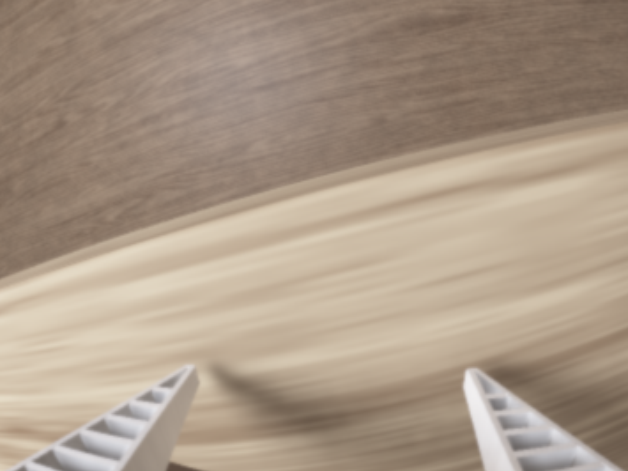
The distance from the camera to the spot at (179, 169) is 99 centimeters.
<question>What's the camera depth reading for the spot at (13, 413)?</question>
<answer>About 15 centimeters</answer>
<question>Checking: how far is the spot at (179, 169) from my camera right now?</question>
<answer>99 centimeters</answer>
